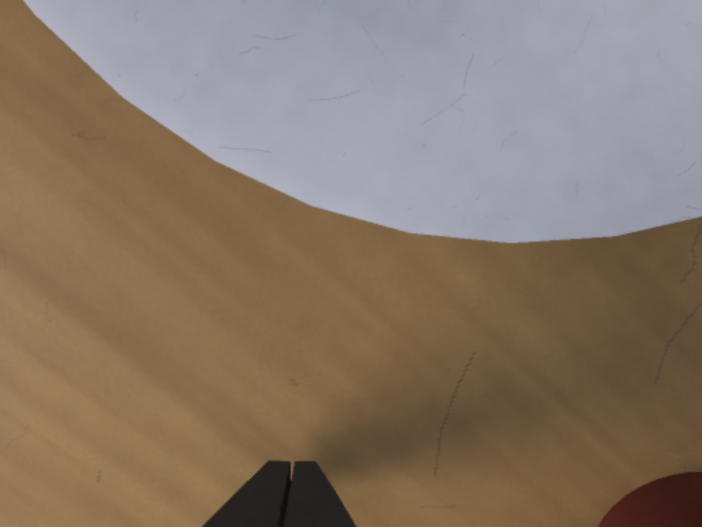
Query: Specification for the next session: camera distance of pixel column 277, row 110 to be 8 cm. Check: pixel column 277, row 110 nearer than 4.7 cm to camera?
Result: no
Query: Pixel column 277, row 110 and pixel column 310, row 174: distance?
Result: 0.9 cm
